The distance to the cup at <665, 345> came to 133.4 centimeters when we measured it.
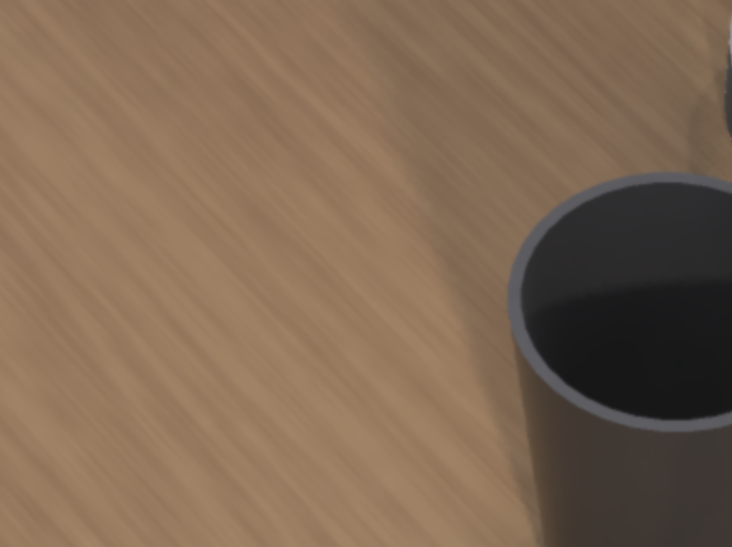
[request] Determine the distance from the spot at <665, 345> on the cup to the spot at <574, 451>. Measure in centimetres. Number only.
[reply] 9.2
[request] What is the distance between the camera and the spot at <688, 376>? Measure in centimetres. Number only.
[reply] 134.3
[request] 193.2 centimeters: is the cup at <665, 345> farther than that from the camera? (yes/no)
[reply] no
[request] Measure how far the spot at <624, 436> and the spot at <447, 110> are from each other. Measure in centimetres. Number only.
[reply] 28.7
